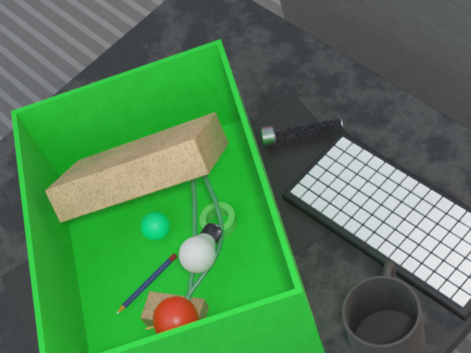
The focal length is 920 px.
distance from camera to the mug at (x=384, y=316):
44.7 in
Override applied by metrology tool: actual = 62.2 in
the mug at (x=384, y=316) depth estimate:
62.2 in
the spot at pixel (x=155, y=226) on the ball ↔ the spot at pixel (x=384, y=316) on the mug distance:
18.1 in
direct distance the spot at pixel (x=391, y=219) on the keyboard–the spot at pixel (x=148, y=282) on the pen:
18.3 in
